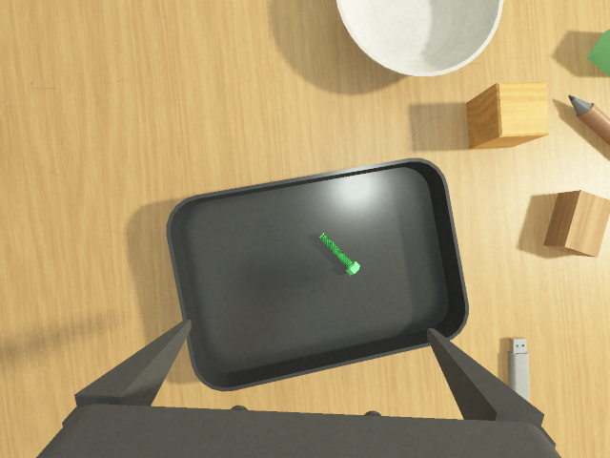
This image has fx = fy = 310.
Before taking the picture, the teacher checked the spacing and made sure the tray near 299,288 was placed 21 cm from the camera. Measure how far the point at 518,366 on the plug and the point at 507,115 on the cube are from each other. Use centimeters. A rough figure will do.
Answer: I get 17 cm.
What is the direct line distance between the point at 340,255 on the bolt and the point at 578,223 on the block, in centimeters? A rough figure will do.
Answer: Straight line: 16 cm.
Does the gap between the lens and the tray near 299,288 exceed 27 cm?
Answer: no
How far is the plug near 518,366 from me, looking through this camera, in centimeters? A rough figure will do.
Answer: 22 cm from the camera.
